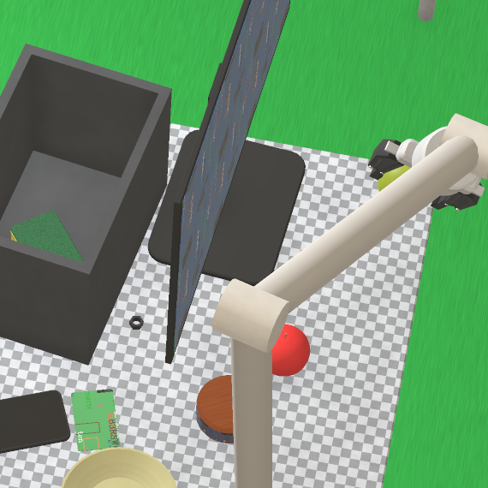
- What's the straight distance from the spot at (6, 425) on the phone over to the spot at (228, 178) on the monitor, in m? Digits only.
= 0.43
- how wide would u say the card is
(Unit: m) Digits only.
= 0.05
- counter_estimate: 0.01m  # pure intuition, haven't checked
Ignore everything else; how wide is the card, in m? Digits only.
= 0.05
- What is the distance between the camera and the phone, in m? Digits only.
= 3.7
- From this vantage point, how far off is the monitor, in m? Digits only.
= 3.77
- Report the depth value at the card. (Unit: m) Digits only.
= 3.71
